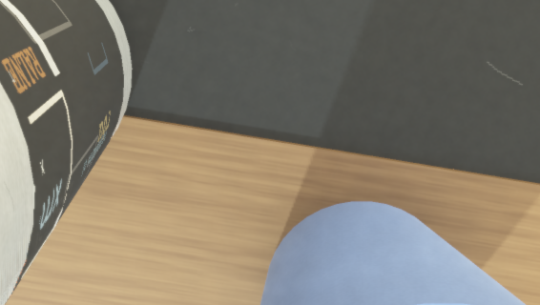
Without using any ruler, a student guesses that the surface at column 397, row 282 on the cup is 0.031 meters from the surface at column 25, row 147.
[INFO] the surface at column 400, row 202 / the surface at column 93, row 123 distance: 0.099 meters.
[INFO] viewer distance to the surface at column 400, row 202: 0.213 meters.
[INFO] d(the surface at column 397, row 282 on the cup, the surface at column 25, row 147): 0.074 meters.
